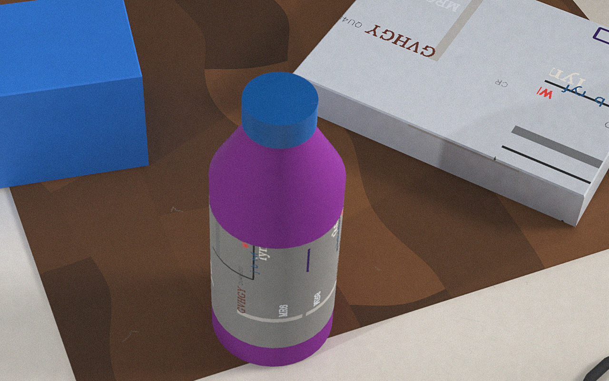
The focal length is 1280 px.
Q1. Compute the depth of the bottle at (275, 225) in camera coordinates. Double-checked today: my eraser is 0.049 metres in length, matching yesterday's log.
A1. That's 0.514 metres.

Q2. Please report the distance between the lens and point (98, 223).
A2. Estimated at 0.641 metres.

